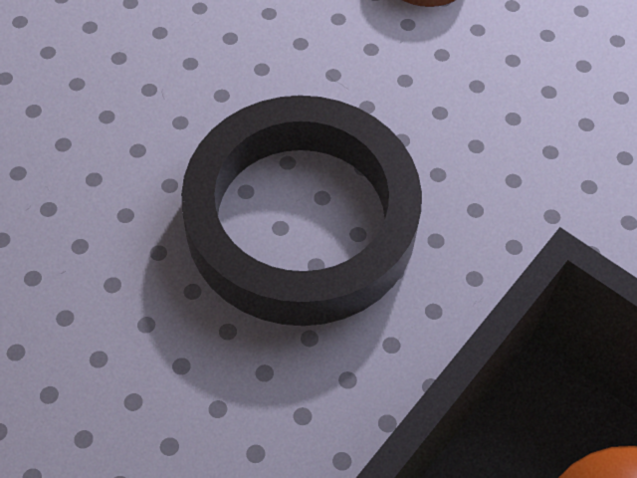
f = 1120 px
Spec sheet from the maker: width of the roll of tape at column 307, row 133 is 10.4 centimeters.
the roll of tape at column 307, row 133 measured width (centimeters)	10.4
